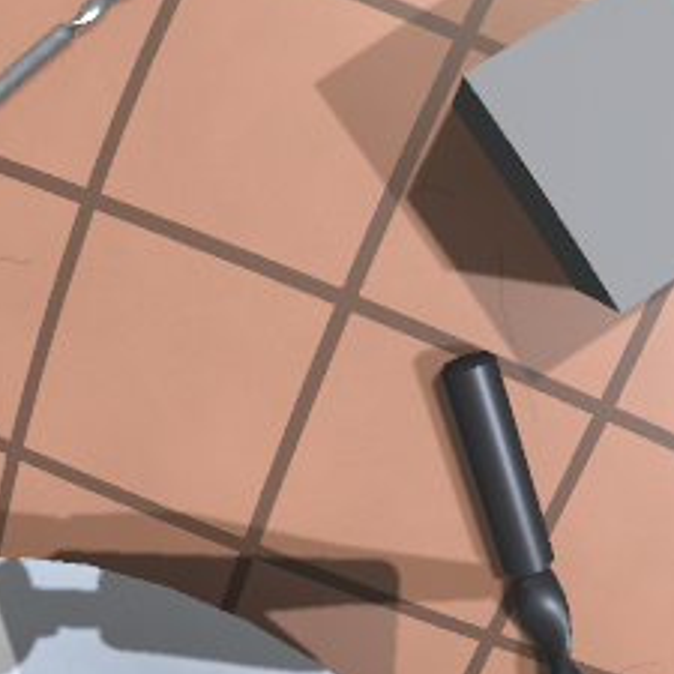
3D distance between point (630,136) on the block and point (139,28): 8.3 centimeters
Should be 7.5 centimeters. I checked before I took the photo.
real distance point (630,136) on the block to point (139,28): 7.5 centimeters
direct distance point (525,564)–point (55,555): 7.9 centimeters
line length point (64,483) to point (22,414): 1.3 centimeters
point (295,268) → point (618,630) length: 8.1 centimeters
